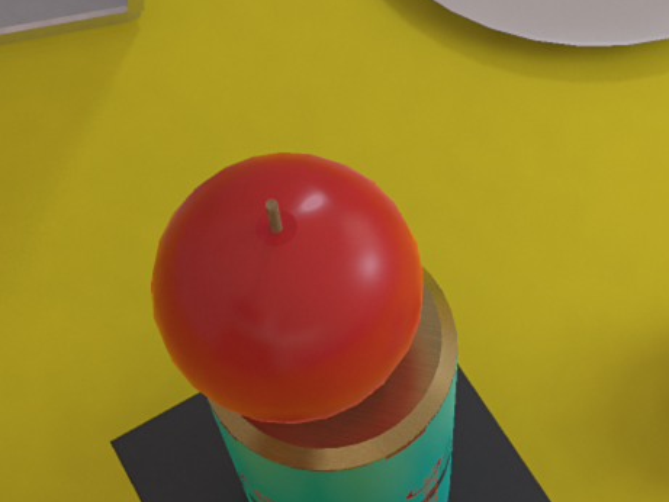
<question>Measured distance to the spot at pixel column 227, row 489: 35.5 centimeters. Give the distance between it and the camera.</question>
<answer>35.5 centimeters</answer>
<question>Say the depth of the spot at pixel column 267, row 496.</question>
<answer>28.8 centimeters</answer>
